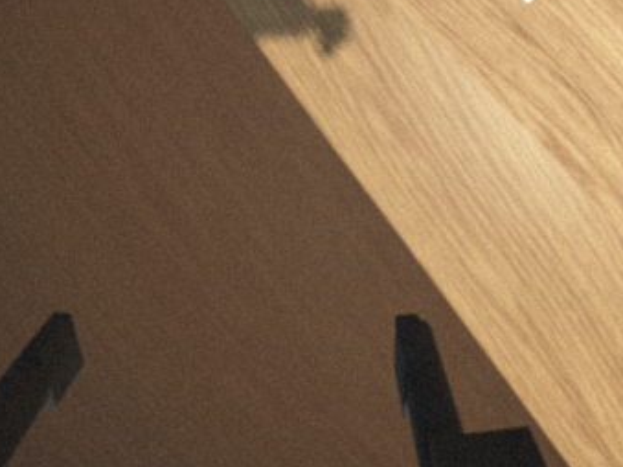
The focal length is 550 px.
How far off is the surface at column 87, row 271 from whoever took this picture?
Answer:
158.7 centimetres
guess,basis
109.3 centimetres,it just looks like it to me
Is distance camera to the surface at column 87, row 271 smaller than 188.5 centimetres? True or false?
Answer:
true
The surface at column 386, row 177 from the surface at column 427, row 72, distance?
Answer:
8.9 centimetres
